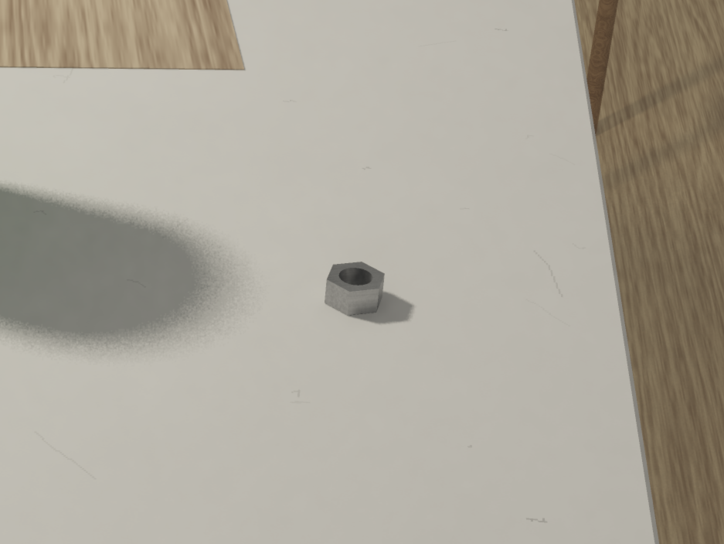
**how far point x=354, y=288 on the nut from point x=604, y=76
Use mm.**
2298 millimeters

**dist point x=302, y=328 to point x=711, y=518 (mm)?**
1578 millimeters

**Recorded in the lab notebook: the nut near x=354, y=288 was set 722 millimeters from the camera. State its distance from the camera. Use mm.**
722 millimeters

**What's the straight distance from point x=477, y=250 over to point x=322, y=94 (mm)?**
146 millimeters

